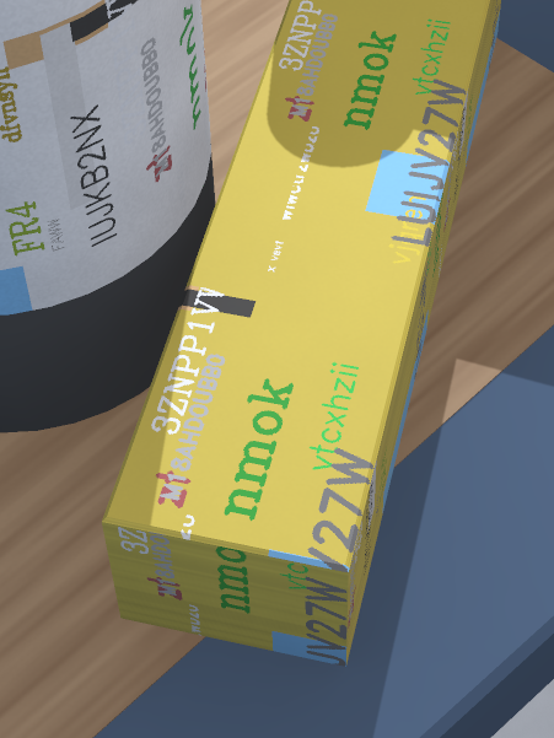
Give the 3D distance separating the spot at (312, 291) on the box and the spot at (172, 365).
roughly 0.032 m

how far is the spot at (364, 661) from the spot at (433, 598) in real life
roughly 0.019 m

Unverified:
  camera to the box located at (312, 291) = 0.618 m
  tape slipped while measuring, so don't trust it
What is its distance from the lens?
roughly 0.326 m

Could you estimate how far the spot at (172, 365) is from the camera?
roughly 0.316 m

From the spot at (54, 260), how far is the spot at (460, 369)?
roughly 0.097 m

